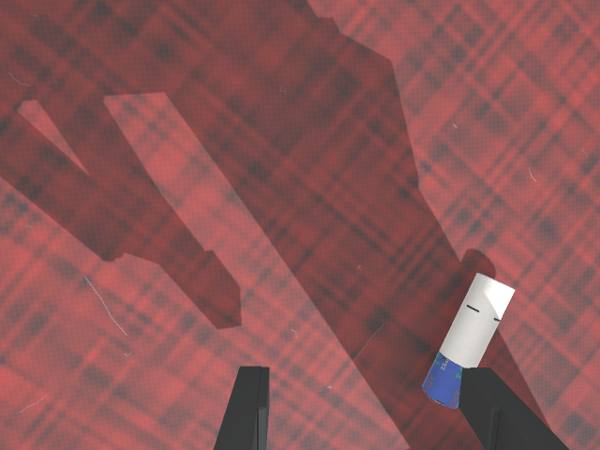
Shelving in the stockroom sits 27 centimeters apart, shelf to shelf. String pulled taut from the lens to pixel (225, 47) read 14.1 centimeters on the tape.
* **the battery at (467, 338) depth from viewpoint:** 15.5 centimeters
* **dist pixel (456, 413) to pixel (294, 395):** 6.7 centimeters
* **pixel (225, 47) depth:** 14.1 centimeters
